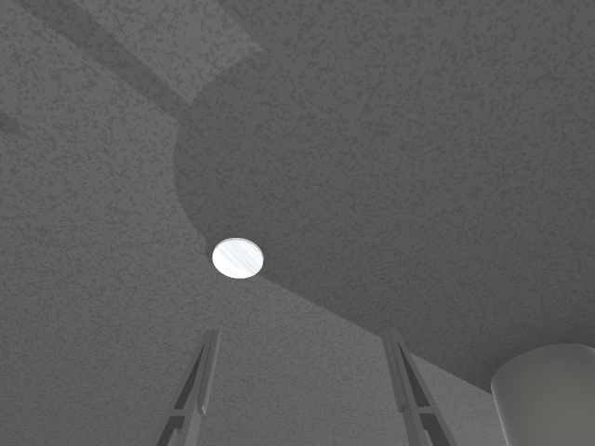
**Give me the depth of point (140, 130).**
roughly 12.7 cm

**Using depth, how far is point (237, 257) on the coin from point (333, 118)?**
roughly 7.1 cm

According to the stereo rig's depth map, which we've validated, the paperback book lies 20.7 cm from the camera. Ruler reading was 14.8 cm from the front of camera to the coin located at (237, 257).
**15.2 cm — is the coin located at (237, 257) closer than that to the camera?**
yes

